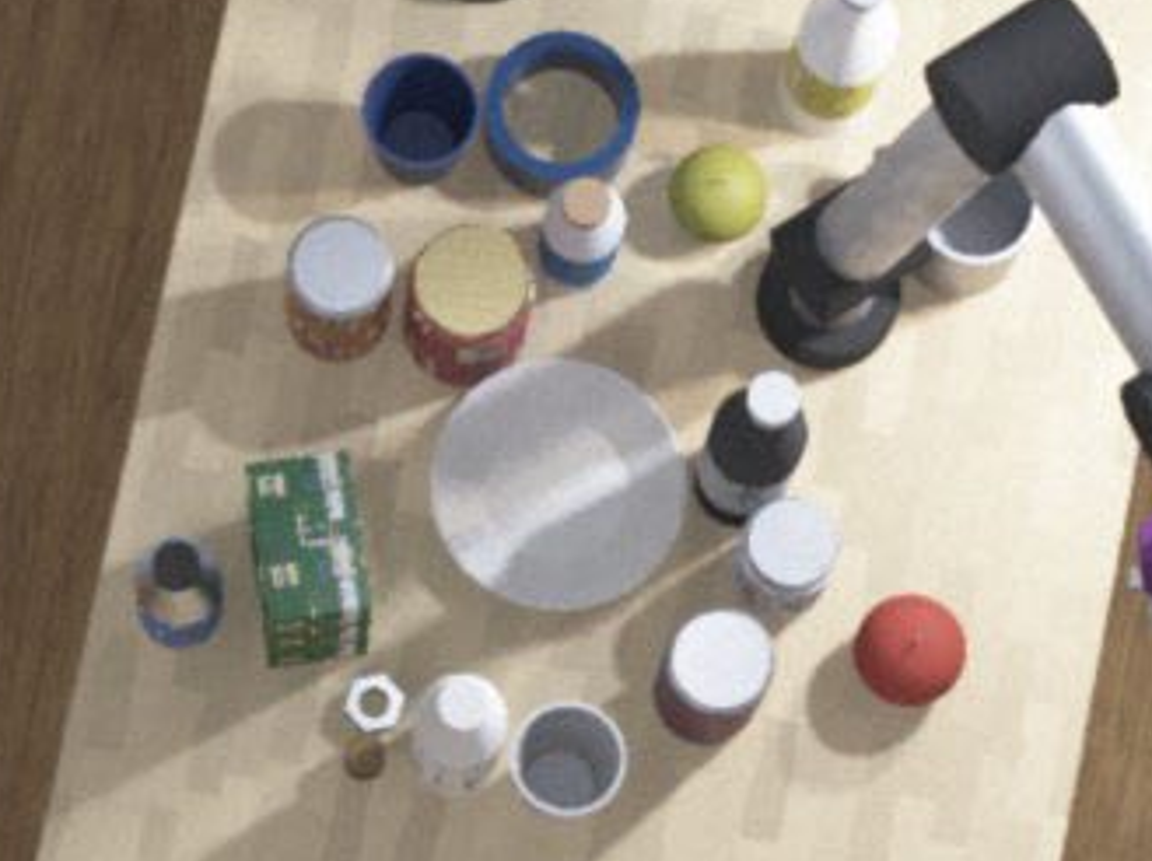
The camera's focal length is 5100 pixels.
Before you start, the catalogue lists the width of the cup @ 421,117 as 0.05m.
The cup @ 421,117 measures 0.05m across.
